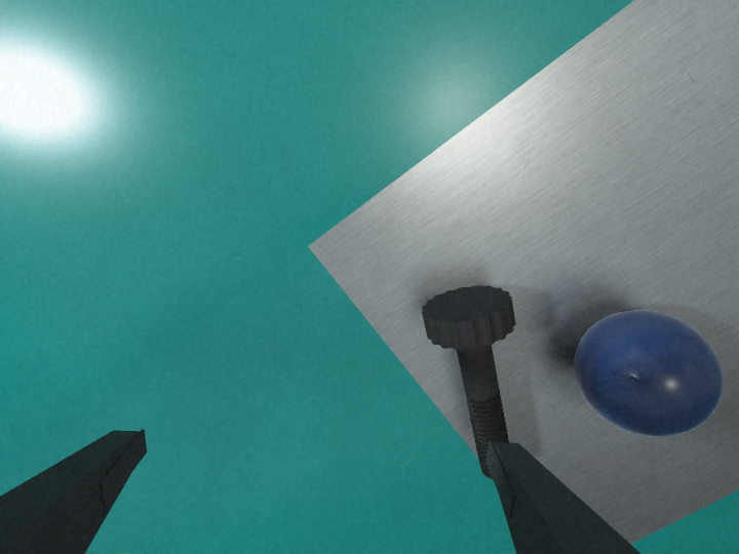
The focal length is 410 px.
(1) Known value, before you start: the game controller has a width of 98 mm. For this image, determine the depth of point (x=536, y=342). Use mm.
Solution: Maybe 255 mm.
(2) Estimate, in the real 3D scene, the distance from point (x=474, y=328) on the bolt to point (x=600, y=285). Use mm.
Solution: It comes to 98 mm.
